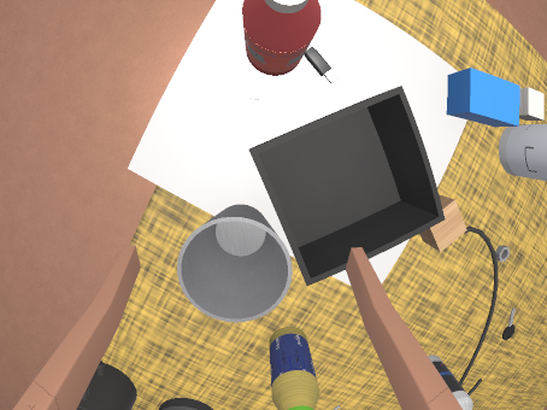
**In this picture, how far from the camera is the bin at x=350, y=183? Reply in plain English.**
The z-distance from the camera to the bin at x=350, y=183 is 32.5 cm.

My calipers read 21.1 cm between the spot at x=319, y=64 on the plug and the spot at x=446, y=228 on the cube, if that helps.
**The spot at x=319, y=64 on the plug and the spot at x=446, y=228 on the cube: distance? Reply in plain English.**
The spot at x=319, y=64 on the plug and the spot at x=446, y=228 on the cube are 21.1 cm apart.

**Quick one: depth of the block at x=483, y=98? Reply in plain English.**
The block at x=483, y=98 sits 27.4 cm from the camera.

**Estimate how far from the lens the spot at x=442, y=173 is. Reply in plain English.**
The spot at x=442, y=173 has a depth from the camera of 33.3 cm.

